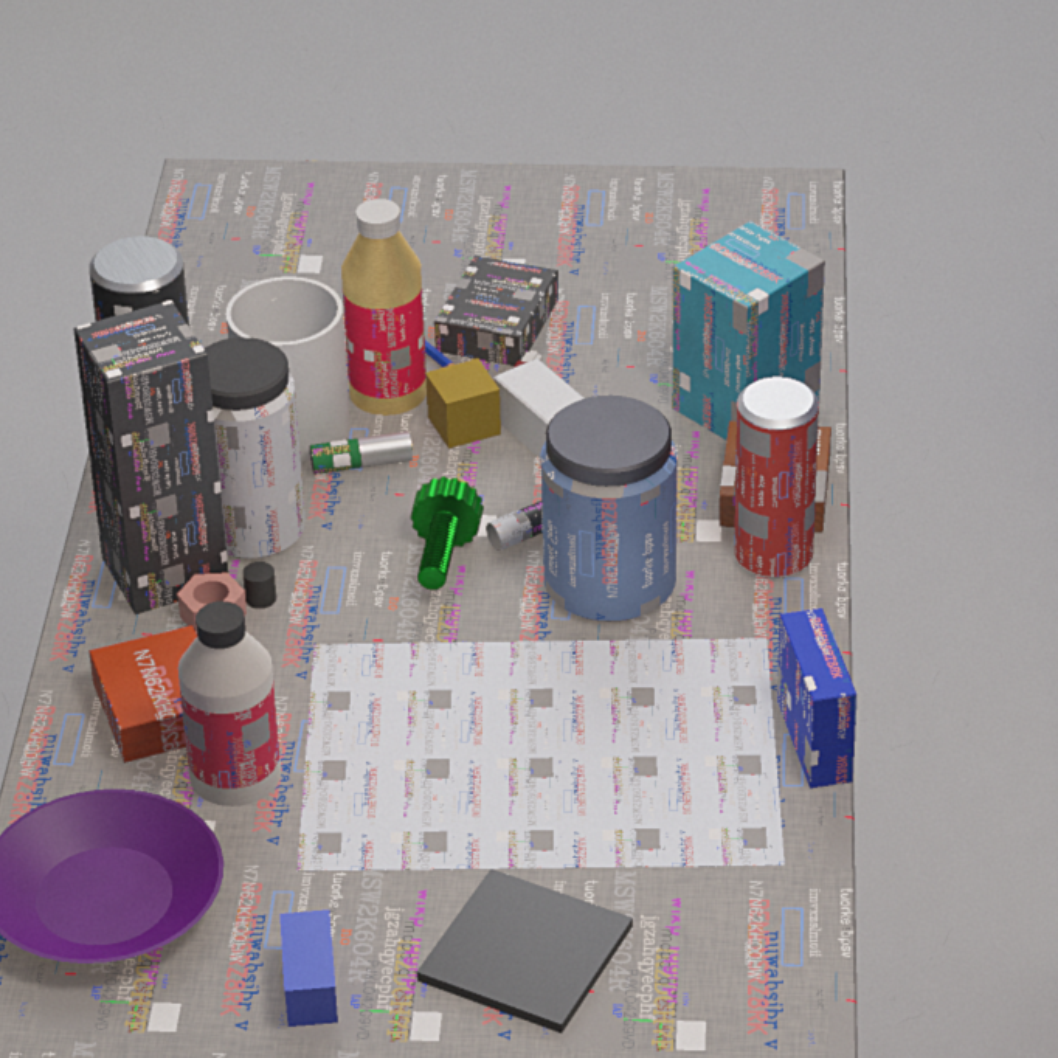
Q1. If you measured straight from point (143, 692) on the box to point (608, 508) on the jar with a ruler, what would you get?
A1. 0.32 meters.

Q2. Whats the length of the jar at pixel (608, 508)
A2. 0.15 meters.

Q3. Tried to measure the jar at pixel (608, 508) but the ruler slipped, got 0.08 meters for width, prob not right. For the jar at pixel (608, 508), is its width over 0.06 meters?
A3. Yes.

